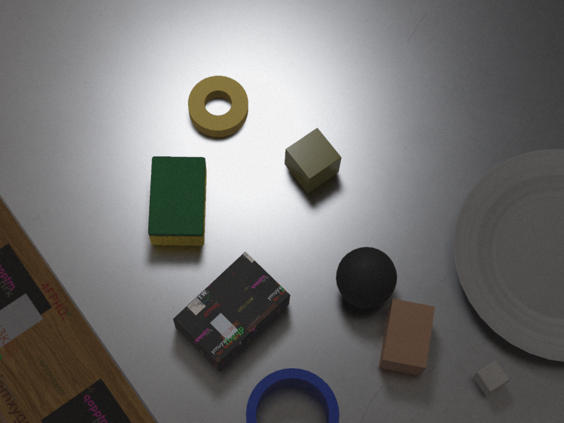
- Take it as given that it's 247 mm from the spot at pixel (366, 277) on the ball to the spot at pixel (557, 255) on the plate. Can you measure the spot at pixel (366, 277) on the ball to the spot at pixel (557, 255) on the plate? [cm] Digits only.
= 24.7
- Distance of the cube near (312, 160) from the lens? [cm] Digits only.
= 129.6
